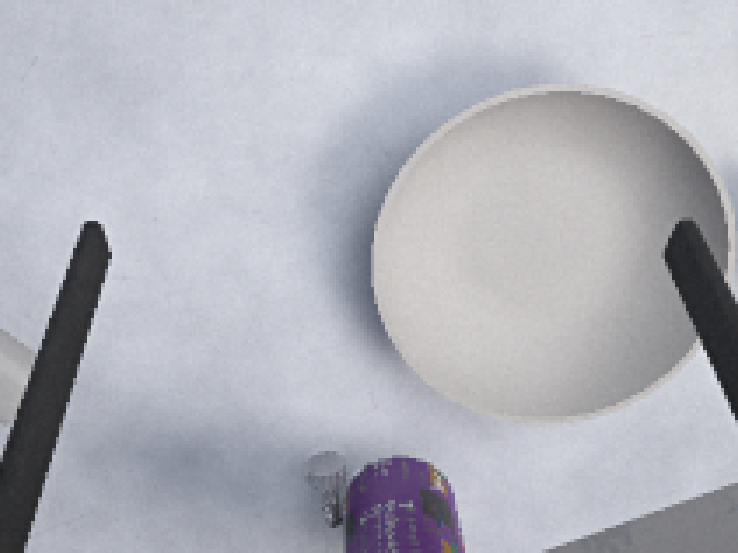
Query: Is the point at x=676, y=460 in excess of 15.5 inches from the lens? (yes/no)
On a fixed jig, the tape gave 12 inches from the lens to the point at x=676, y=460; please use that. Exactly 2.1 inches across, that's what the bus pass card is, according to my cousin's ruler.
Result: no
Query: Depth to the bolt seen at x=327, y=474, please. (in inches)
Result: 11.3 inches
